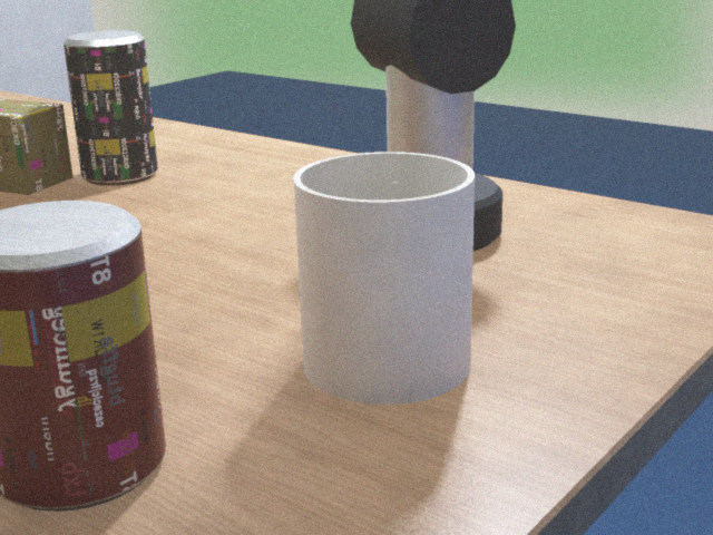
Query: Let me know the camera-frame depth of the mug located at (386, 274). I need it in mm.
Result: 437 mm
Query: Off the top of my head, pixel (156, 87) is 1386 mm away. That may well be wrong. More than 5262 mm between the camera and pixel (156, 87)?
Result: yes
